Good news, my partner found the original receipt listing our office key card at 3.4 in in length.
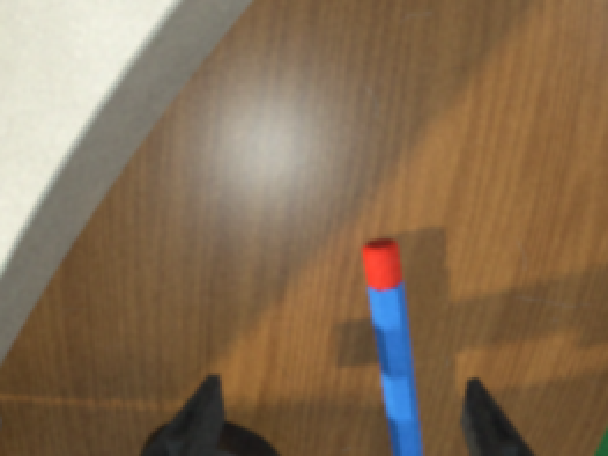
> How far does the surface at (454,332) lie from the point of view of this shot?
5.9 in
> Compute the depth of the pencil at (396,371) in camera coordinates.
5.7 in
